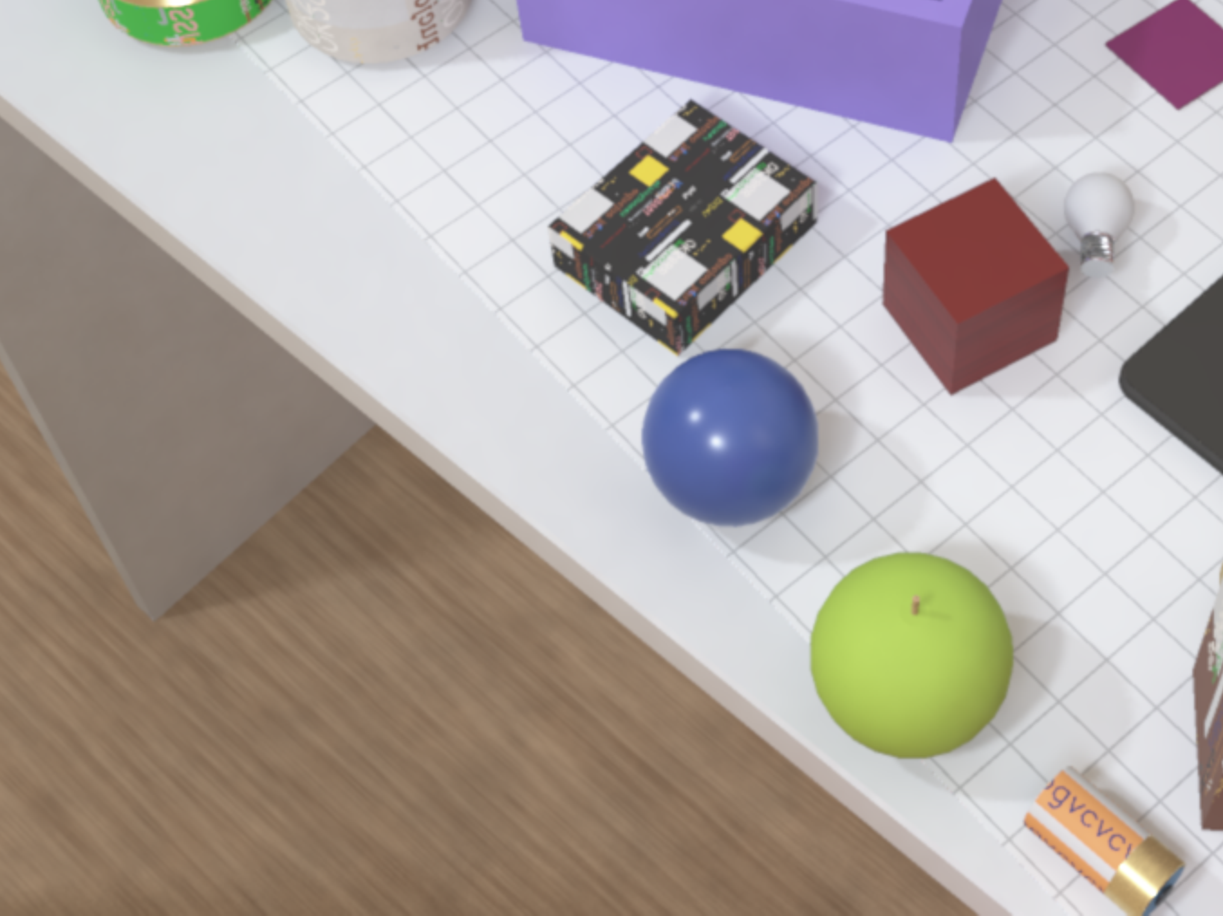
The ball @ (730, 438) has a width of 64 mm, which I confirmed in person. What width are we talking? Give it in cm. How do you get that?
Physical size ≈ 6.4 cm, as given
So the width is 6.4 cm.
